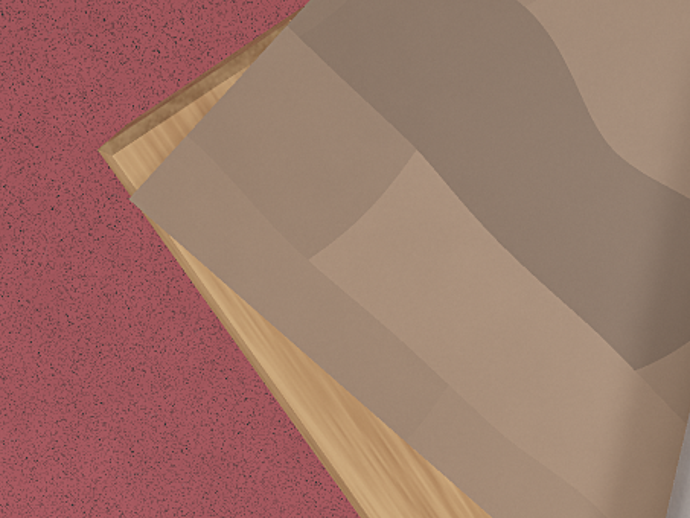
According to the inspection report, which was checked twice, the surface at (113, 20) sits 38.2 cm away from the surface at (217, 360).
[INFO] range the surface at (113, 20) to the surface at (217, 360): 38.2 cm.
